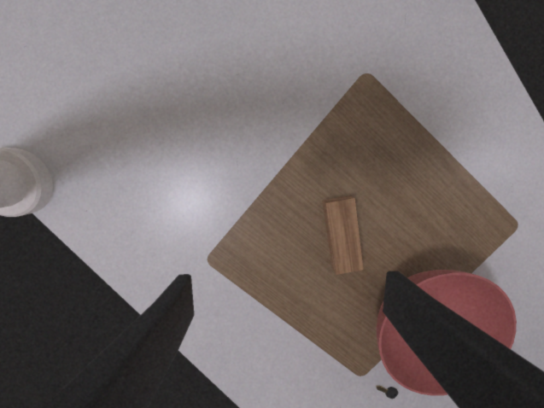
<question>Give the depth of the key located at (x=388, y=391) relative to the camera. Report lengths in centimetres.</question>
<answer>40.2 cm</answer>
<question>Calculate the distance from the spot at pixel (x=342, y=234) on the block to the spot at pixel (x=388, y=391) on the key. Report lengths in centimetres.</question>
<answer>30 cm</answer>
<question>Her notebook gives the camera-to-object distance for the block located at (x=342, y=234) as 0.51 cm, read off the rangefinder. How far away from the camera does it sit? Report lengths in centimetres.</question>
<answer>It looks closer to 32.9 cm, so I'd double-check that 0.51 cm.</answer>
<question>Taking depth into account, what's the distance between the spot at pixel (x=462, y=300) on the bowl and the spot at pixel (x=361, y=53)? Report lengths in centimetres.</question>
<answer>38.2 cm</answer>
